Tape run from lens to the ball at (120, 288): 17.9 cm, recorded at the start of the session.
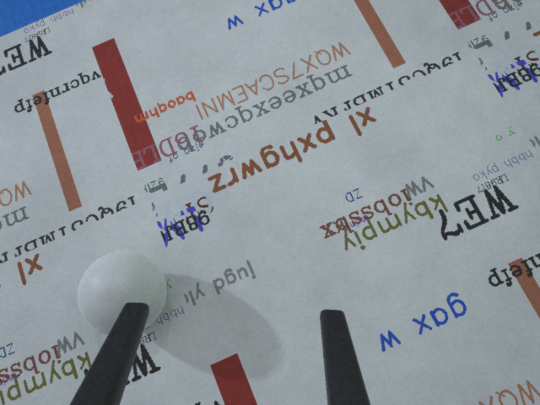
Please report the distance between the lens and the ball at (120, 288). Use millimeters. 179 millimetres
